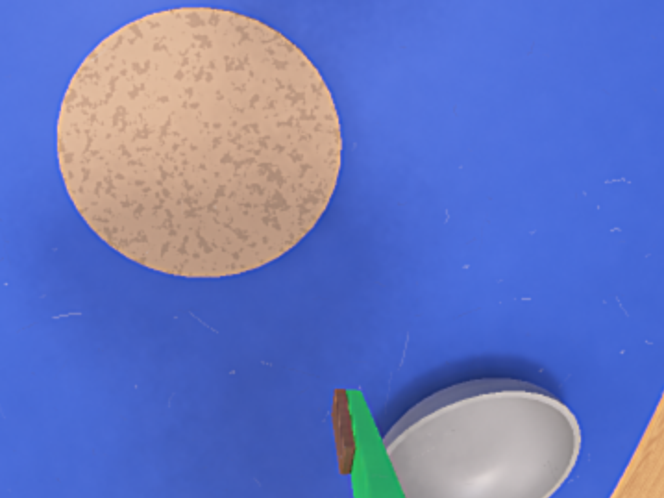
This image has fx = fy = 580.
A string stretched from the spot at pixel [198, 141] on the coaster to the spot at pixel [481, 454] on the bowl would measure 20 centimetres.
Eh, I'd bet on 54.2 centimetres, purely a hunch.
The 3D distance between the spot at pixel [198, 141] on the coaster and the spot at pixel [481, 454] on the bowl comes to 20 centimetres.
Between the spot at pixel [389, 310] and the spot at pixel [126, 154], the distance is 11.6 centimetres.
